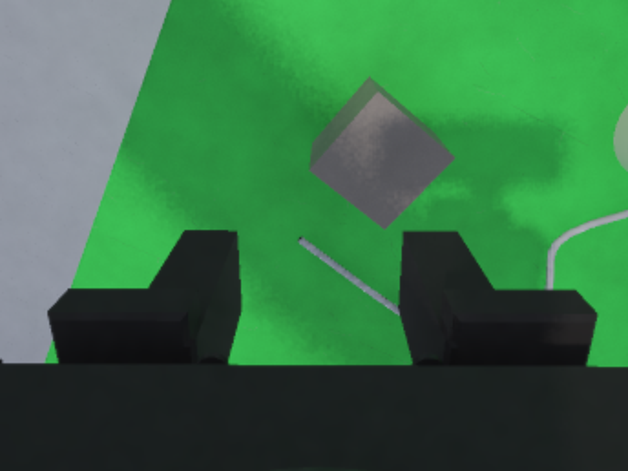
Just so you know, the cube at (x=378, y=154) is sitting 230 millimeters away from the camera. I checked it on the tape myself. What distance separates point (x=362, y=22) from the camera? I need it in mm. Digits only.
249

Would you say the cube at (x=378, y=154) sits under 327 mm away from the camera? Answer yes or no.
Yes

